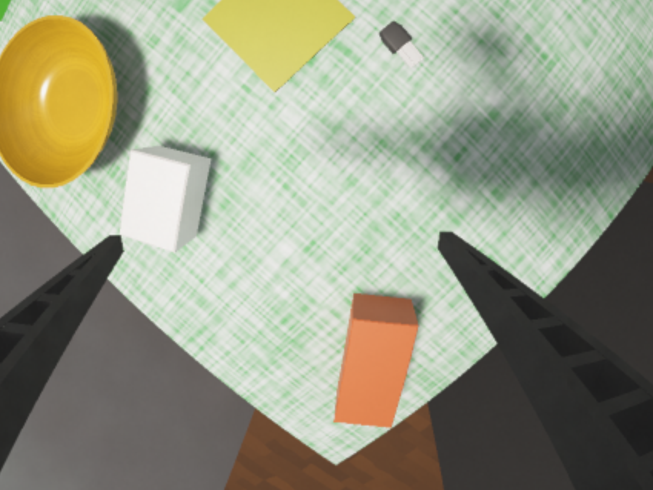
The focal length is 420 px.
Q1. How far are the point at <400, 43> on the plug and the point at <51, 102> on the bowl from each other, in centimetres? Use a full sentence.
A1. The straight-line distance between the point at <400, 43> on the plug and the point at <51, 102> on the bowl is 28.6 centimetres.

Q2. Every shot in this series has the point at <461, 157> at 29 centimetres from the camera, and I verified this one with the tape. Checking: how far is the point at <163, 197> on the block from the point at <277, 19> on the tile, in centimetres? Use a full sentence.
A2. The 3D distance between the point at <163, 197> on the block and the point at <277, 19> on the tile comes to 15.1 centimetres.

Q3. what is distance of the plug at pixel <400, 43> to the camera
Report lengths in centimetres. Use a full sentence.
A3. Along the camera's viewing axis, the plug at pixel <400, 43> is 25.8 centimetres out.

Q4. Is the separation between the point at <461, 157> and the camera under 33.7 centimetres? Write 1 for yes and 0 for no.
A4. 1

